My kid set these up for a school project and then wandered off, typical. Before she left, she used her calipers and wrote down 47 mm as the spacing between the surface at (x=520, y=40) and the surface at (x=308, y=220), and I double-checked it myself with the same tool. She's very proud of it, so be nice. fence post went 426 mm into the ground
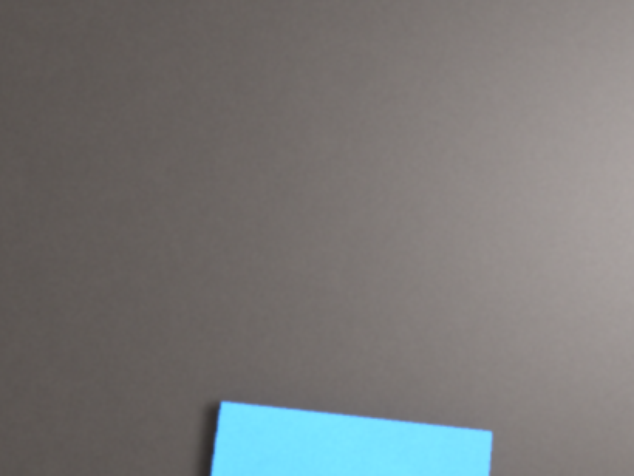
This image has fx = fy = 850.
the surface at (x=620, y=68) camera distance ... 142 mm.
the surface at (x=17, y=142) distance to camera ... 120 mm.
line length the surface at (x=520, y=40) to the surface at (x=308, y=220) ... 47 mm.
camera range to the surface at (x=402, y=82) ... 133 mm.
